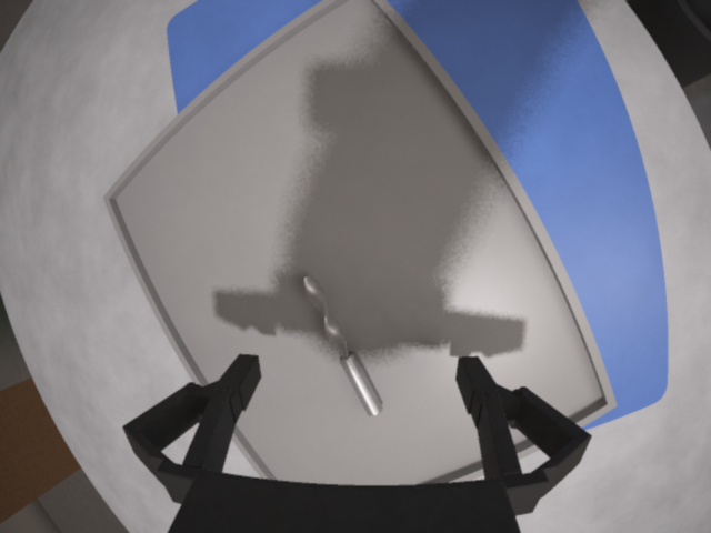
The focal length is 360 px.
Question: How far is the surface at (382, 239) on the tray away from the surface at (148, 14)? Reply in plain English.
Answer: A straight line from the surface at (382, 239) on the tray to the surface at (148, 14) would be 27.1 centimetres long.

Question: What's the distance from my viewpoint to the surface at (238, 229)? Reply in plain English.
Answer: The depth of the surface at (238, 229) is 20.7 centimetres.

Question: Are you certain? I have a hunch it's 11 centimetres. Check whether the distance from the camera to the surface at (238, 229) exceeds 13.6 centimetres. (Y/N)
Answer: Y.

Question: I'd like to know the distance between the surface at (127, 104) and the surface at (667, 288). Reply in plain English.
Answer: A straight line from the surface at (127, 104) to the surface at (667, 288) would be 40.2 centimetres long.

